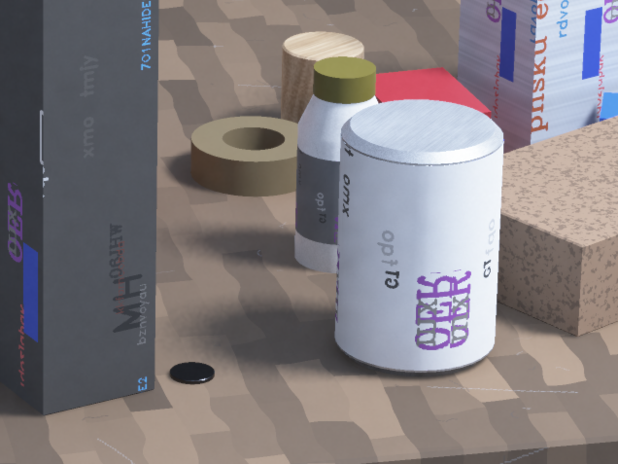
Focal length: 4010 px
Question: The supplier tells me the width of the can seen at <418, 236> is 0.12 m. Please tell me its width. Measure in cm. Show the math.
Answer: Actual size ≈ 12.0 cm (given)
Answer: 12.0 cm
